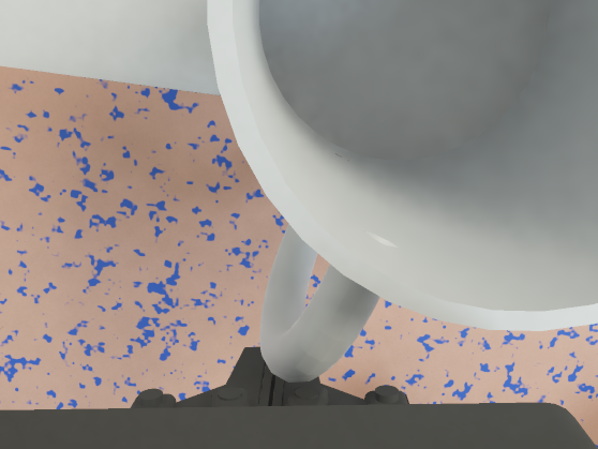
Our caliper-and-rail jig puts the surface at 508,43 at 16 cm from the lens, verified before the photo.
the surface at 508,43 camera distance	16 cm
